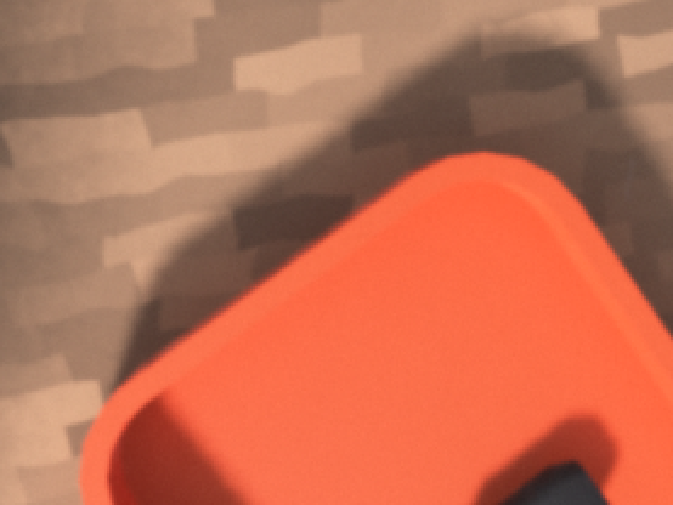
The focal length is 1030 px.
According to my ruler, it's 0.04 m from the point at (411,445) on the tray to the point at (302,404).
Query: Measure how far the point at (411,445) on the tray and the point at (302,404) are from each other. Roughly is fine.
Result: 0.04 m
